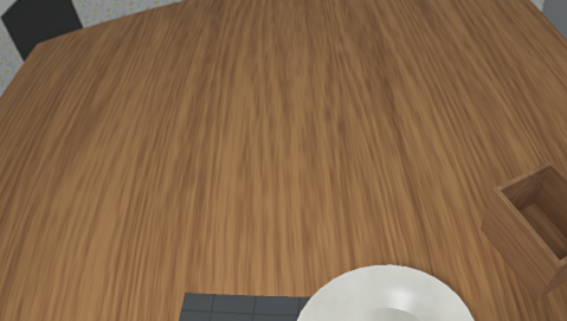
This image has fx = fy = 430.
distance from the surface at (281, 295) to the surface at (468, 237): 0.198 m.
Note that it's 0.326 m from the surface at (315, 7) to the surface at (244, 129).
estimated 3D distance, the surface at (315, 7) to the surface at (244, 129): 0.326 m.
